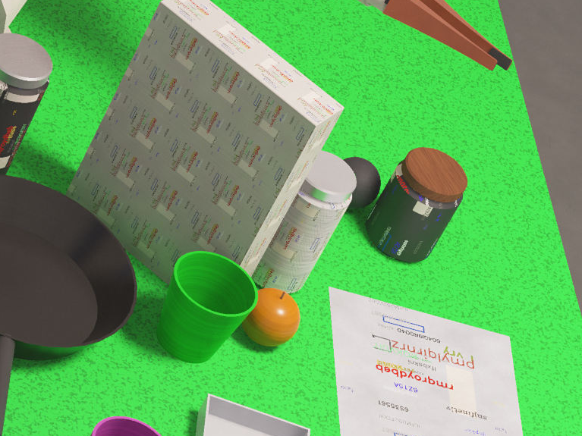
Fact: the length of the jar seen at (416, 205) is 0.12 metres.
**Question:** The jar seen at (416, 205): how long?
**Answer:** 0.12 metres.

